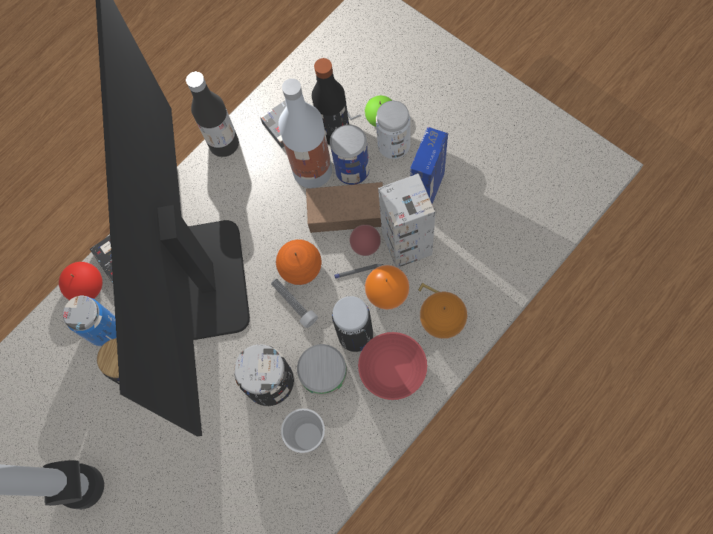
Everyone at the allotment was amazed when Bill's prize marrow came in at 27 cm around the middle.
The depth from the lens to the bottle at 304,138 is 139 cm.
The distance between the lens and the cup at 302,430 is 142 cm.
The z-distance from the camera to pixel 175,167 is 146 cm.
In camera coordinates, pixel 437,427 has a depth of 212 cm.
